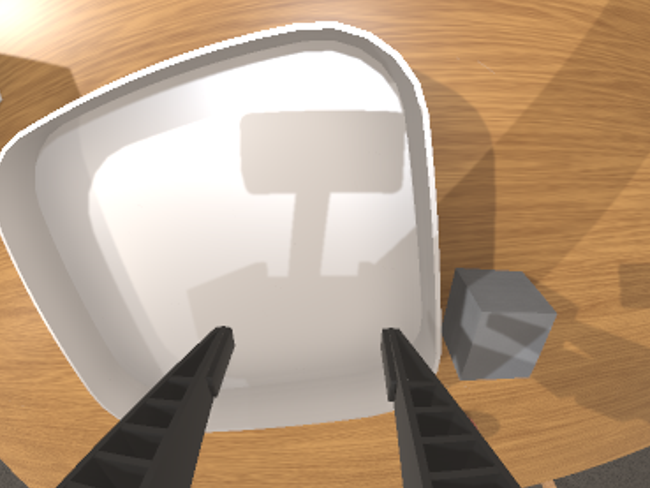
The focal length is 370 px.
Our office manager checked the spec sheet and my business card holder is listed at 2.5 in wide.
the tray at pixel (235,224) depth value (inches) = 8
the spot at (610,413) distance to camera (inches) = 11
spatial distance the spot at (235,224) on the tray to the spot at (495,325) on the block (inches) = 6
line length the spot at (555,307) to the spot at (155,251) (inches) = 10
